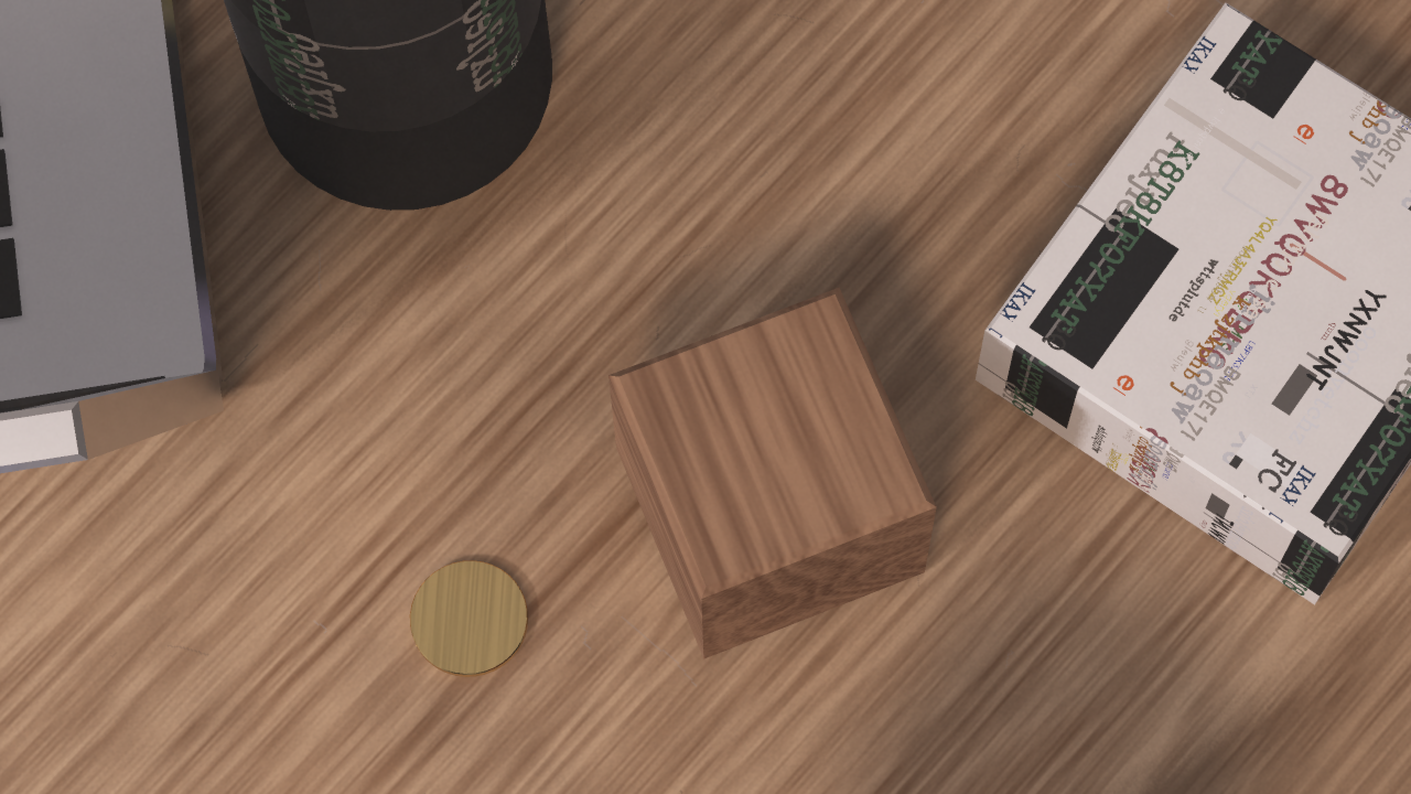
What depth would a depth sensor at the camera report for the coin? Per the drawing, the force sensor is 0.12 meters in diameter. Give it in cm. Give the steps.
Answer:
True span ≈ 2.2 cm
Endpoints: (410, 618), (527, 618)
Span in pixels = 527 - 410 = 117 px
Focal length ≈ 3510 px
Depth = focal length · true span / span in pixels = 3510 · 2.2 / 117 = 66.0 cm
